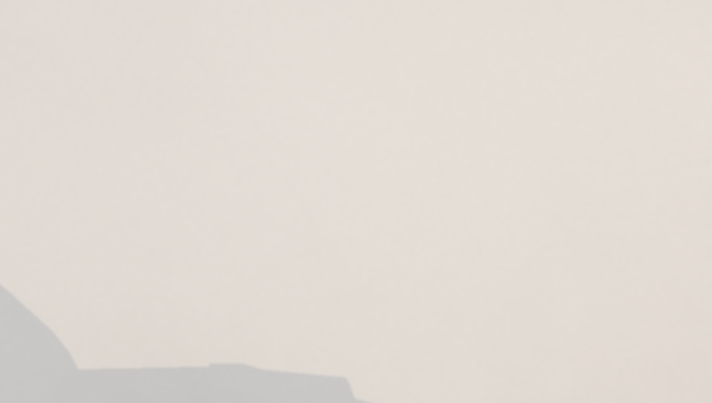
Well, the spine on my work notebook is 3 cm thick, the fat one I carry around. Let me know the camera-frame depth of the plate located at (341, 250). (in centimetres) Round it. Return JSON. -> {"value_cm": 12}
